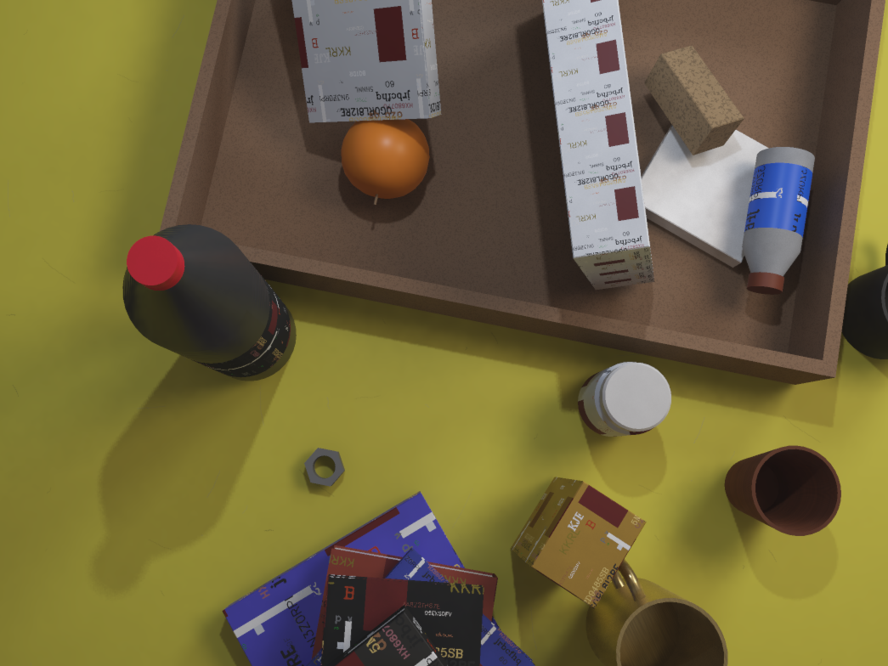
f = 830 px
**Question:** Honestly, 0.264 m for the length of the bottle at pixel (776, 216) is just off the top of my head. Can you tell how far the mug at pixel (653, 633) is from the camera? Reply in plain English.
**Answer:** 0.756 m, roughly.

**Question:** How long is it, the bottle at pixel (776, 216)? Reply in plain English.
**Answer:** It's about 0.133 m long.

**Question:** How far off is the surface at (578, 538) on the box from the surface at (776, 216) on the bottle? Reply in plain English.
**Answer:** Around 0.341 m.

